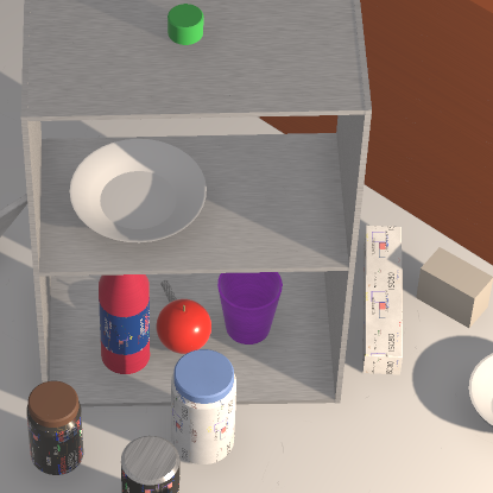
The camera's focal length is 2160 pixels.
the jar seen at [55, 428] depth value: 2.48 meters
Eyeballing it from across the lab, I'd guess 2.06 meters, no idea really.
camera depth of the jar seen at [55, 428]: 2.48 meters
